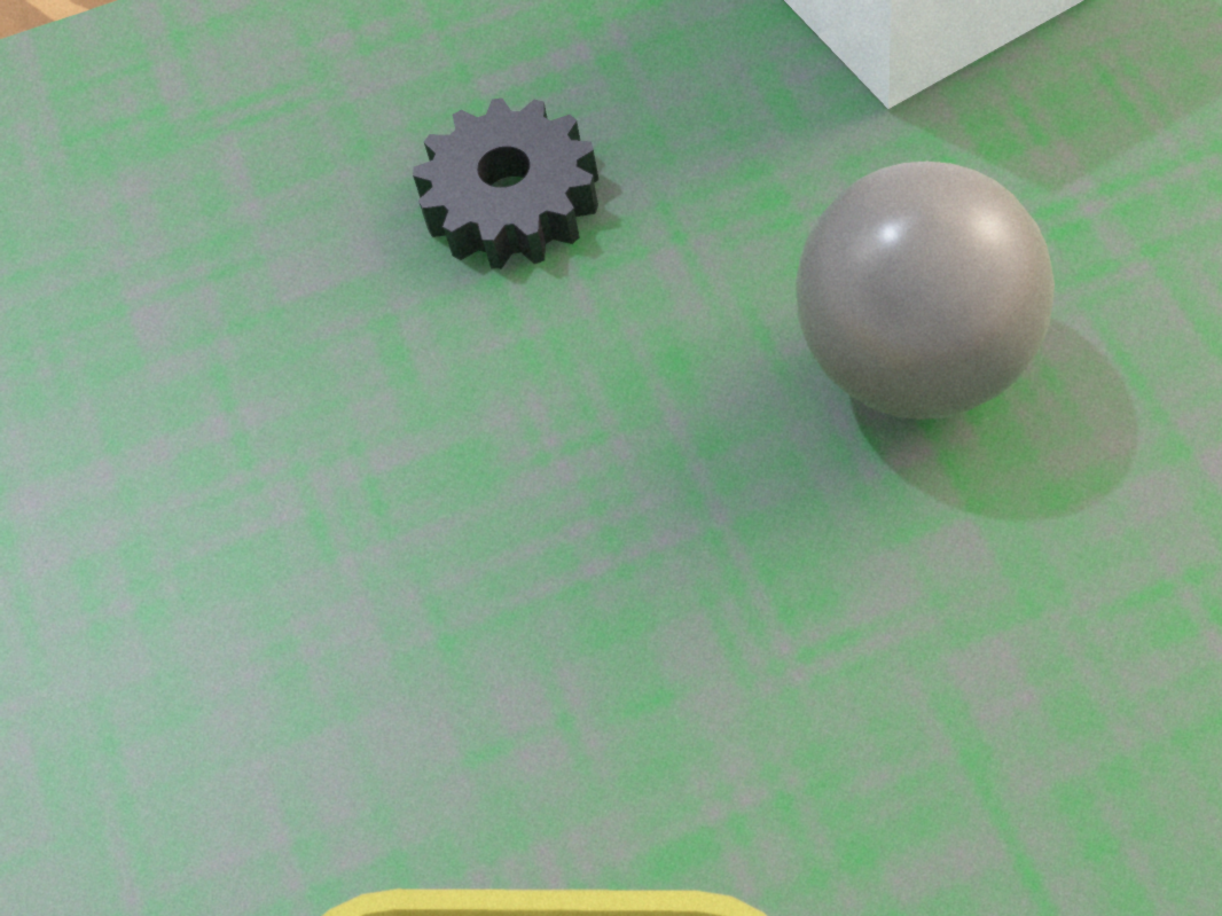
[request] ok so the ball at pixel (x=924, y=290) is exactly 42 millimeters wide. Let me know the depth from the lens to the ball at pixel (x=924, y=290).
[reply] 285 millimeters.
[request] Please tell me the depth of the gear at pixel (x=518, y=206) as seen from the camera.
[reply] 337 millimeters.
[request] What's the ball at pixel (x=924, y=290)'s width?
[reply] 42 millimeters.
